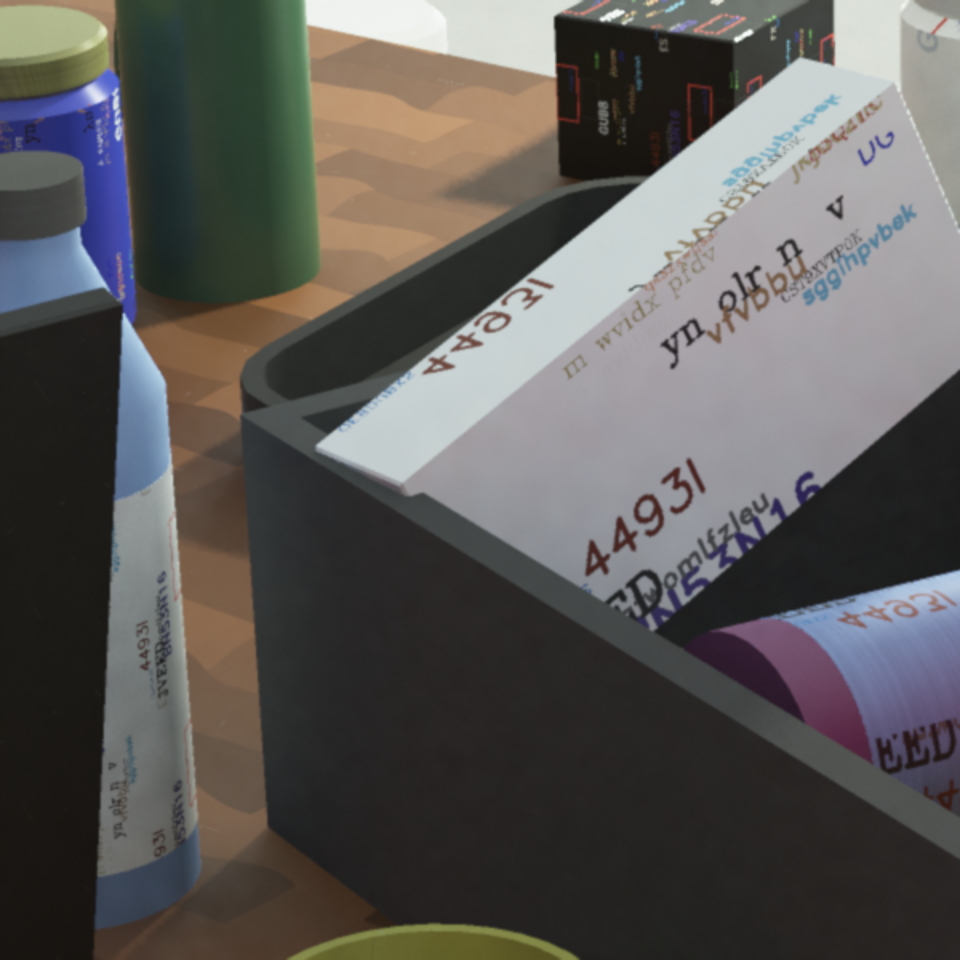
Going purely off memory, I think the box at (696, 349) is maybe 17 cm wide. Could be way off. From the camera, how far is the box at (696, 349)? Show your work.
Physical size ≈ 9.2 cm
Opposite edges: (580, 233), (797, 504)
Size in the image = √((797 − 580)² + (504 − 233)²) = 347 px
Focal length ≈ 4440 px
Distance = focal length × physical size ÷ size in the image = 4440 × 9.2 ÷ 347 = 117.7 cm
